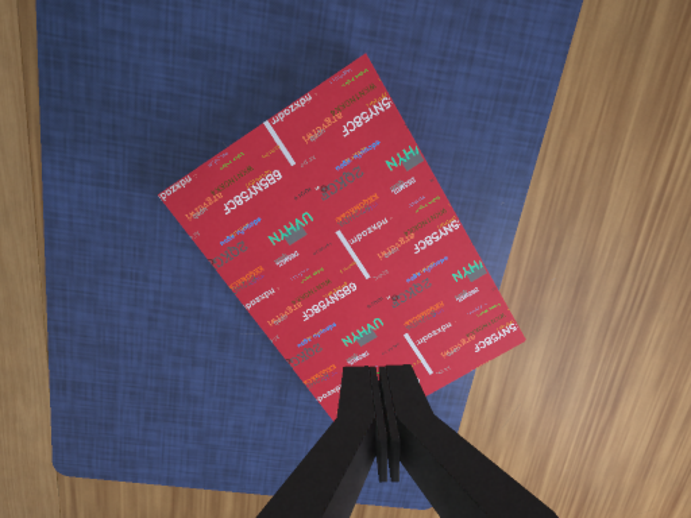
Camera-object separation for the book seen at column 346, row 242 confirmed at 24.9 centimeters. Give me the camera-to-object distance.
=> 24.9 centimeters
